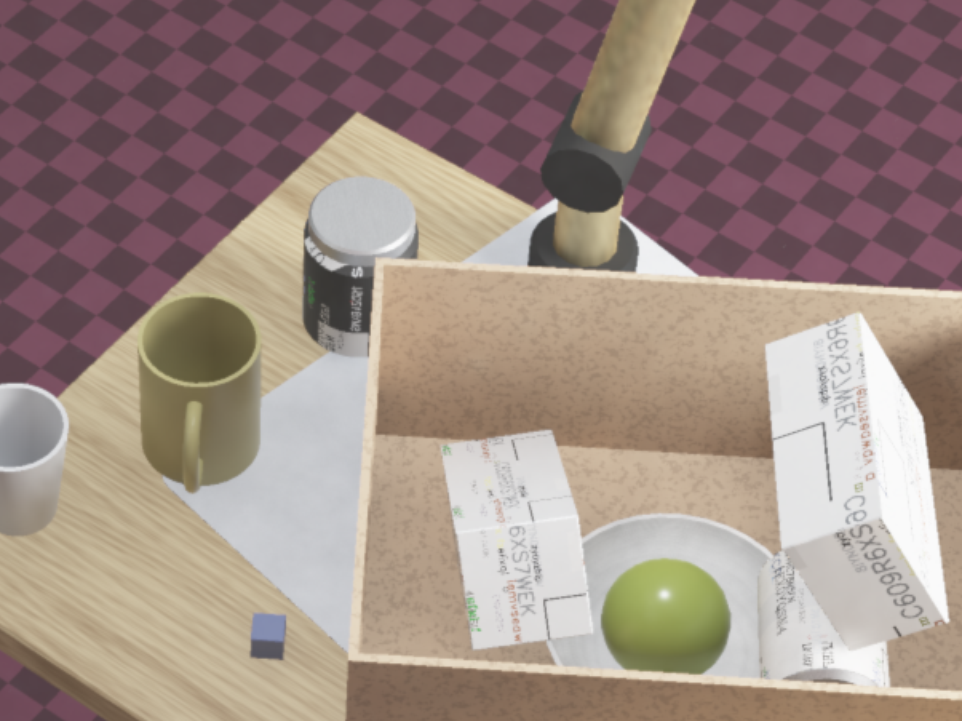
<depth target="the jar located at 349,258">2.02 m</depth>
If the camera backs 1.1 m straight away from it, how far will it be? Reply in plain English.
That comes to 3.12 m.

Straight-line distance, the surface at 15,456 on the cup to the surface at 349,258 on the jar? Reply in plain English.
0.25 m

